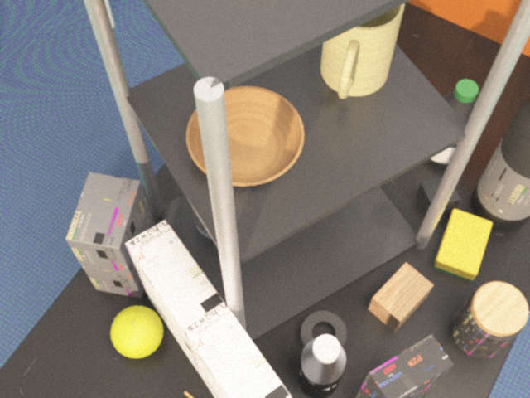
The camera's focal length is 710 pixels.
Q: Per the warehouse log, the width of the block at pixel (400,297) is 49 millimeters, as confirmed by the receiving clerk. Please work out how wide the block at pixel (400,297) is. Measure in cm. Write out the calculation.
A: Physical size: about 4.9 cm (as stated)
Answer: 4.9 cm
